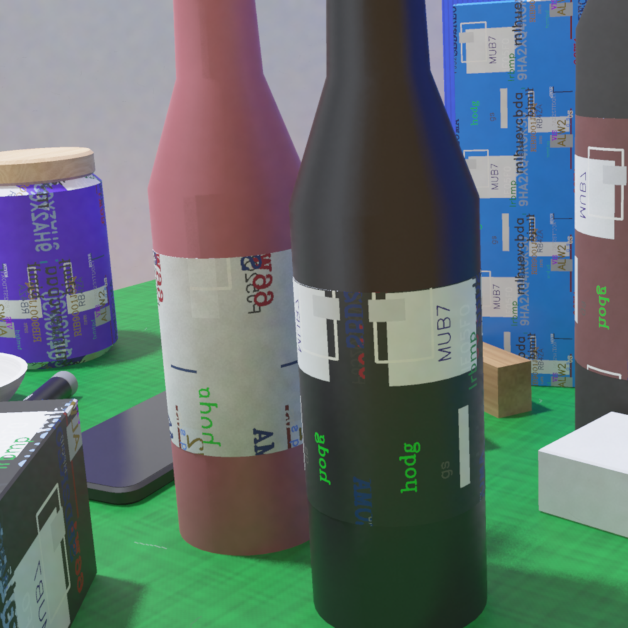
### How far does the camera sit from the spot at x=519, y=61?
about 0.552 m

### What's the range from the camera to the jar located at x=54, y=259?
about 0.659 m

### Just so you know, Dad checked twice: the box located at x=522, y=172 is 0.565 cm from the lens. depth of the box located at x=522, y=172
Roughly 0.565 m. The 0.565 cm figure must have the wrong number or unit.

